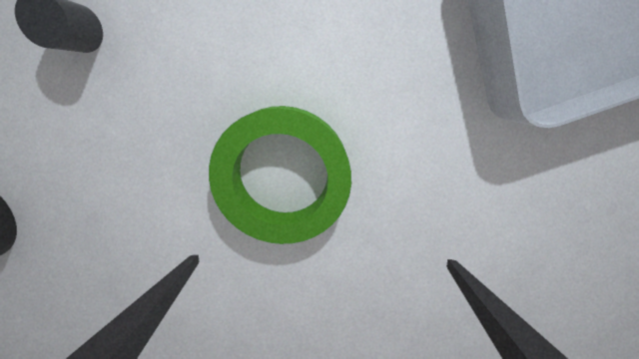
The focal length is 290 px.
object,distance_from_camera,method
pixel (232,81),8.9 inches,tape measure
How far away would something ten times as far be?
89 inches
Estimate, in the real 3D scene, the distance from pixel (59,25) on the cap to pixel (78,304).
about 10.5 inches
